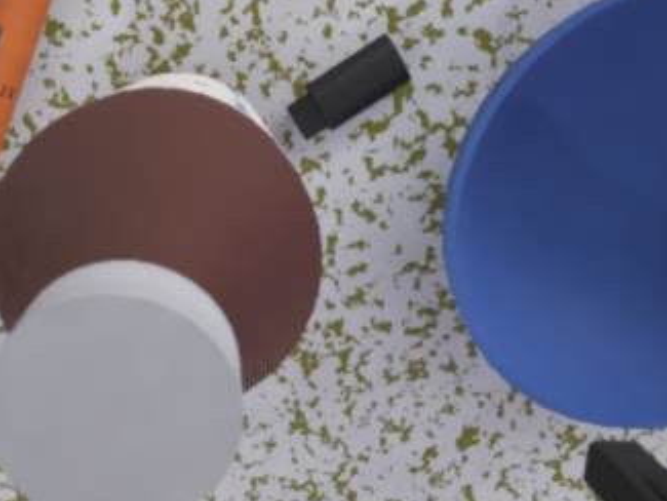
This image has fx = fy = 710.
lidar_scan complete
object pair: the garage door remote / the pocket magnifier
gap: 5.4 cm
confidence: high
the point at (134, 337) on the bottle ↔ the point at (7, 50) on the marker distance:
19.6 cm
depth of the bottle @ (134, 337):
7.6 cm
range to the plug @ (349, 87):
26.1 cm
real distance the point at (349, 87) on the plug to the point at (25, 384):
20.3 cm
